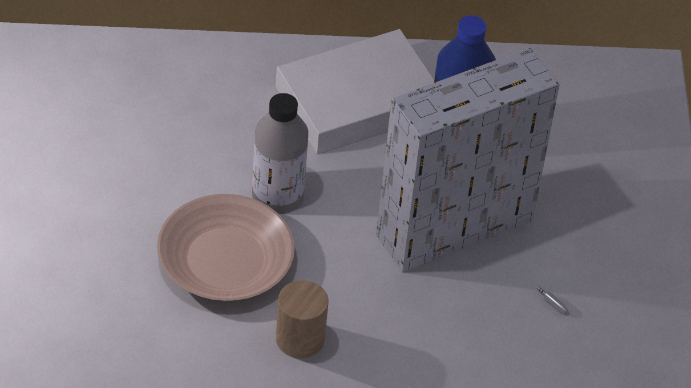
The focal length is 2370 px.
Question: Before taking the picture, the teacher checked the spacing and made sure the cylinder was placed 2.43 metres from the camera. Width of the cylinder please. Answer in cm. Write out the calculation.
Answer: Distance = 243.0 cm (your figure)
Edges: (277, 317), (326, 321)
Size in pixels = √((326 - 277)² + (321 - 317)²) = 49 px
Real size = distance × size in pixels / focal length = 243.0 × 49 / 2370 = 5.0 cm
